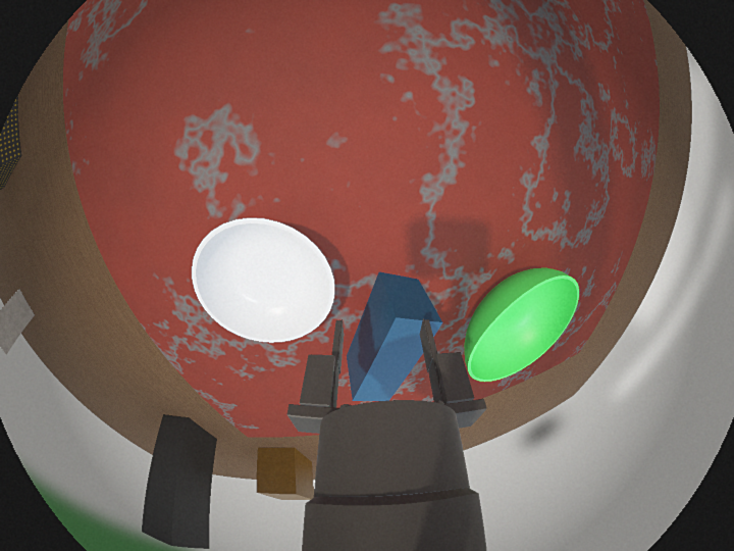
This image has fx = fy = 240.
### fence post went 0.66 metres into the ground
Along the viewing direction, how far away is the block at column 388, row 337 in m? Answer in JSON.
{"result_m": 0.154}

